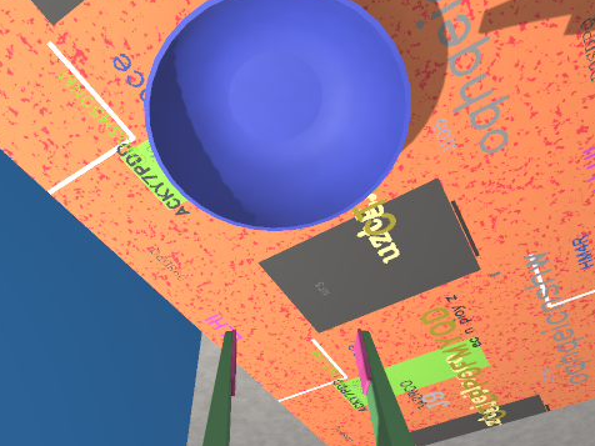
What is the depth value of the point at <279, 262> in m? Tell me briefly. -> Somewhere near 0.396 meters.
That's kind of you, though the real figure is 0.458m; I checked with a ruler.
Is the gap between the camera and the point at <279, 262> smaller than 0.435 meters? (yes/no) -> No
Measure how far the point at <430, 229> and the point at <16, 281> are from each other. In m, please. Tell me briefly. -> Straight line: 0.687 meters.
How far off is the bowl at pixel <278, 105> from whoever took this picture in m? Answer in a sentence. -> The depth is 0.351 meters.
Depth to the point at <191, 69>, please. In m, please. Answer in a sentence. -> It's 0.313 meters away.
